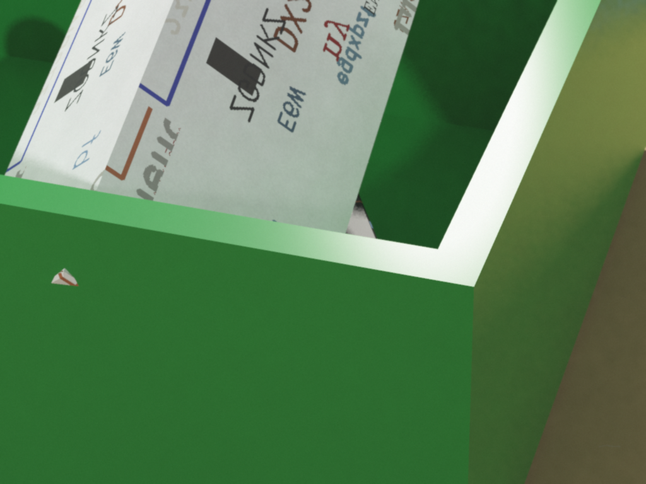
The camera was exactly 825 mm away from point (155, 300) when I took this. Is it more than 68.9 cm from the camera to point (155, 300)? yes
